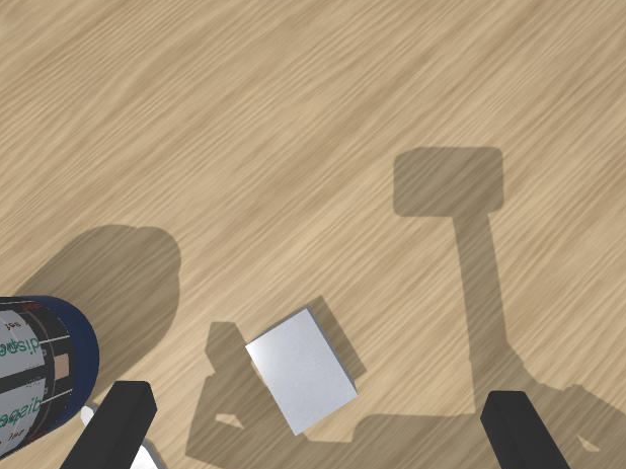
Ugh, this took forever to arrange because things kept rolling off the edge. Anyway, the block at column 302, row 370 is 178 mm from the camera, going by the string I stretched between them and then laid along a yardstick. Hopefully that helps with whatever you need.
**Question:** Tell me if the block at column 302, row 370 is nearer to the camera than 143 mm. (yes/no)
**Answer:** no

